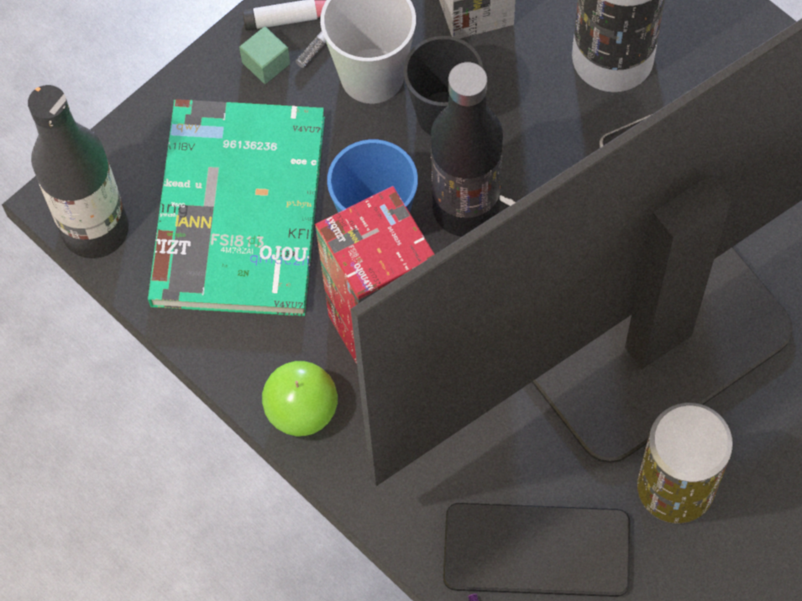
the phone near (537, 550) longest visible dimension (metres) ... 0.15
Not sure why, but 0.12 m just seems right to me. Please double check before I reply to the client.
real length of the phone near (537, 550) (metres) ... 0.15
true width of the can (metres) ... 0.06
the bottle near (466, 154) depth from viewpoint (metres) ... 1.67
